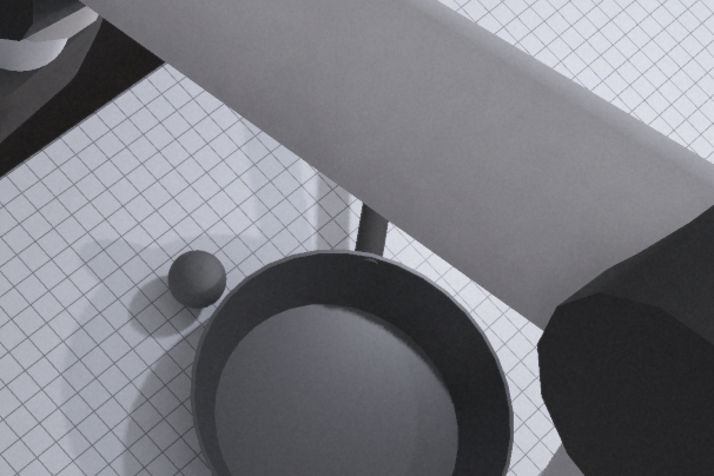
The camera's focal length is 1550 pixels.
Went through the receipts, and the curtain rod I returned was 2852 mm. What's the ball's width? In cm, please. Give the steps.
Distance ≈ 111.5 cm
Endpoints: (167, 279), (225, 279)
Apparent span = 225 - 167 = 58 px
Real span = distance · apparent span / focal length = 111.5 · 58 / 1550 = 4.2 cm
